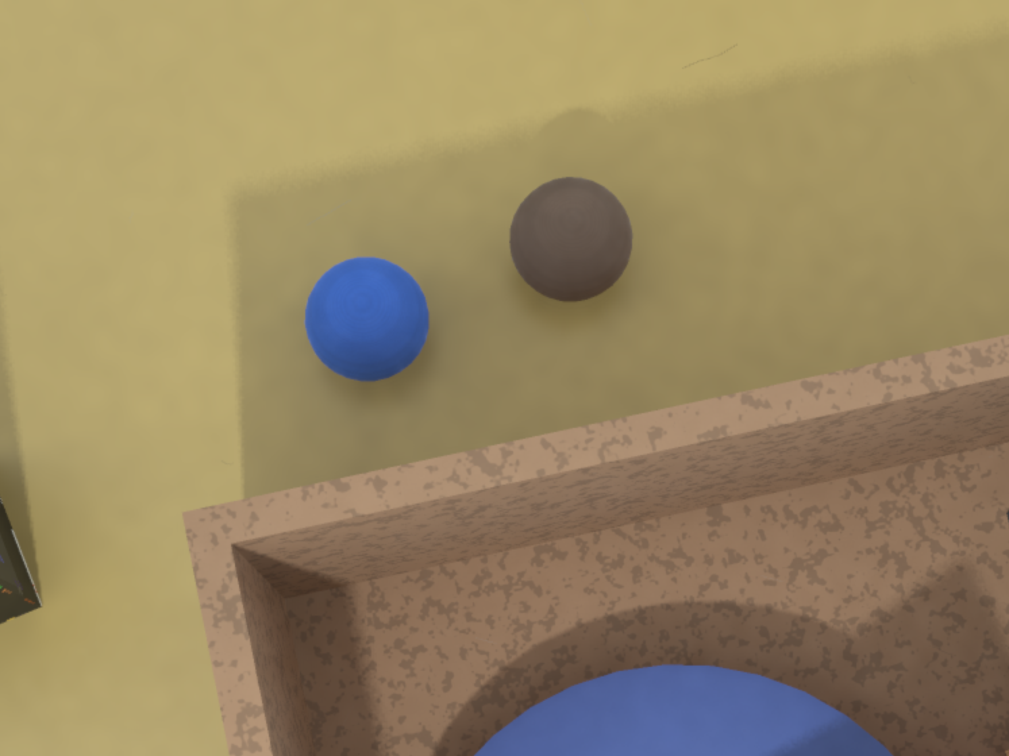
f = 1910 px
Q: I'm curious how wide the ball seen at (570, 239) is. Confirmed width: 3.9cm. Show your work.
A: Actual size ≈ 3.9 cm (your figure)
No estimate is needed, so the answer is 3.9 cm.
